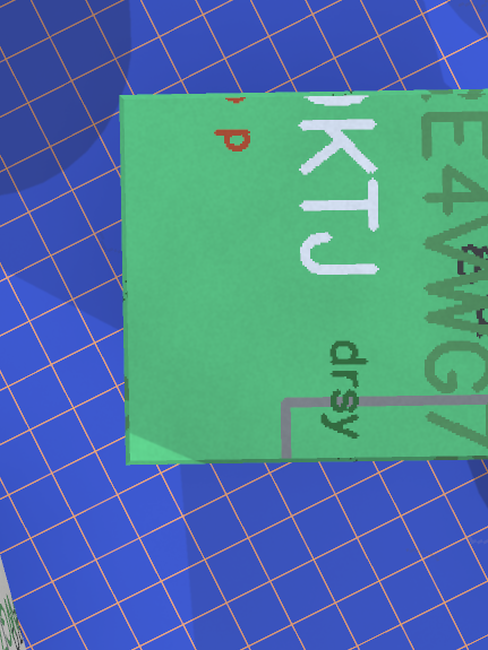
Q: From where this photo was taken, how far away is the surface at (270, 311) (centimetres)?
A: Close to 31.3 cm.
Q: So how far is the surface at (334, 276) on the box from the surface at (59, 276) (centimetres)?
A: Around 20.5 cm.
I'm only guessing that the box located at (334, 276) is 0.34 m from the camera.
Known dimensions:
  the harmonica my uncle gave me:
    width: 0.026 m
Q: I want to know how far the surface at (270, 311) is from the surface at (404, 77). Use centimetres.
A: 20.4 cm
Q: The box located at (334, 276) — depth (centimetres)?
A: I'd estimate 31.2 cm.
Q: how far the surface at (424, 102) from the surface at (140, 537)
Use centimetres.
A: About 23.1 cm.
